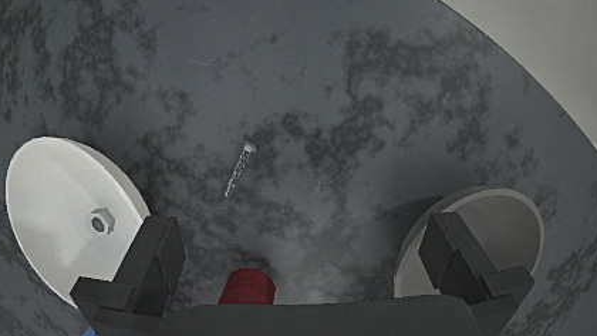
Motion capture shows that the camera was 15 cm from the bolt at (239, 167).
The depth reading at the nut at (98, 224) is 16 cm.
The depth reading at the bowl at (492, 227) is 15 cm.
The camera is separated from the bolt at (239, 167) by 15 cm.
